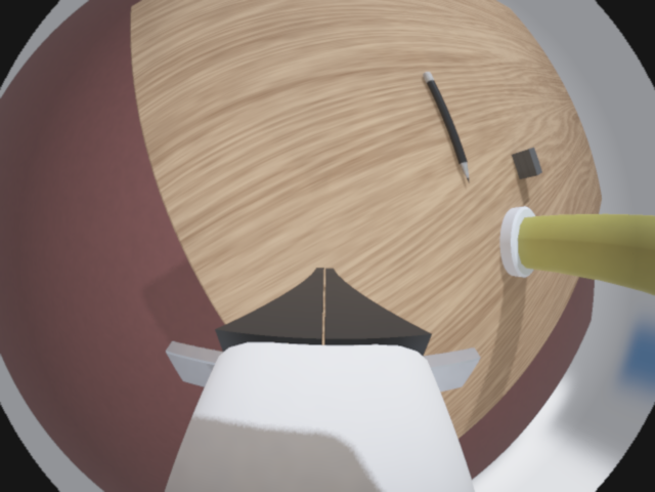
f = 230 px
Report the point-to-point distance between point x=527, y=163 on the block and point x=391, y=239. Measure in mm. 238 mm
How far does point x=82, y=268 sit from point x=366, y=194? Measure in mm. 1568 mm
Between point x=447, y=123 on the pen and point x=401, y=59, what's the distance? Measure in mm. 93 mm
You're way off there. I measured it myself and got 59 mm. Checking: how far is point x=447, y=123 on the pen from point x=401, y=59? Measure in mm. 59 mm
